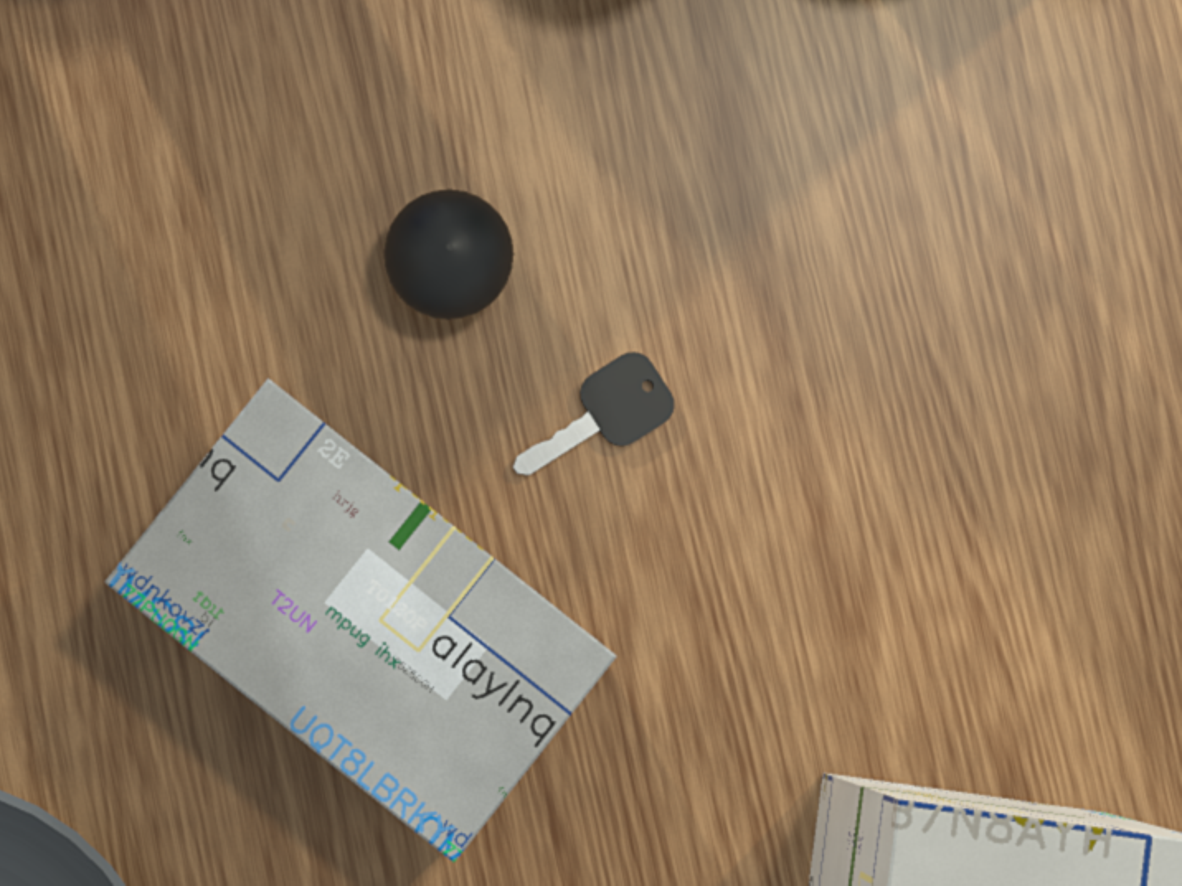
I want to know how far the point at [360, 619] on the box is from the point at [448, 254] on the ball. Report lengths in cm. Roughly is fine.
12 centimeters.
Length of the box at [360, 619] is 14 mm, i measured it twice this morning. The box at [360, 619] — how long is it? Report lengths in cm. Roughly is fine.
It looks closer to 14 centimeters, so I'd double-check that 14 mm.
